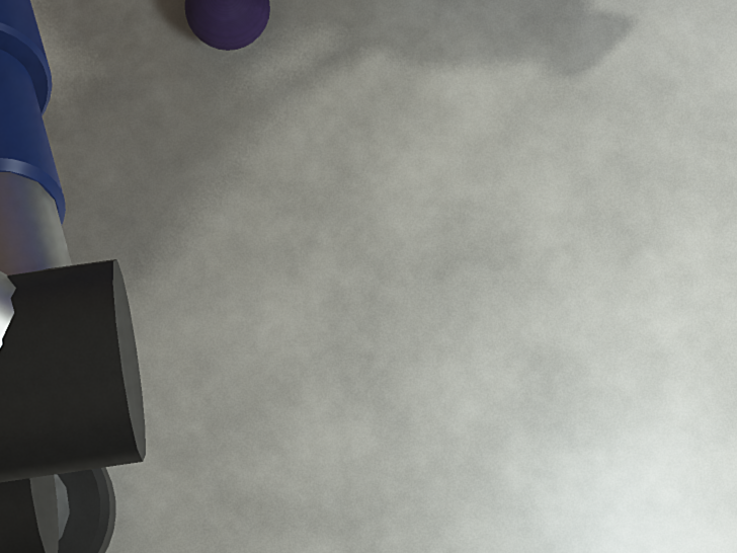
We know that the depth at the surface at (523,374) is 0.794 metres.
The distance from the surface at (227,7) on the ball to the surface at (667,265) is 0.225 metres.
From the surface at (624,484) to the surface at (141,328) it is 0.222 metres.
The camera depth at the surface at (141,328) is 0.793 metres.
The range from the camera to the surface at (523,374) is 0.794 metres.
